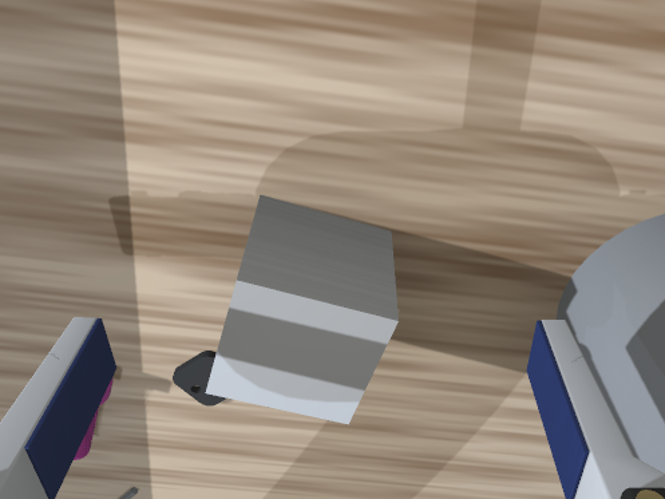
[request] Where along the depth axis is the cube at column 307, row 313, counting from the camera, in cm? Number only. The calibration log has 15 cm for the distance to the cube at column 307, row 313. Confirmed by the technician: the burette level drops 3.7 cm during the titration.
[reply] 15
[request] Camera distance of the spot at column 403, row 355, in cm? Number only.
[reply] 21.4
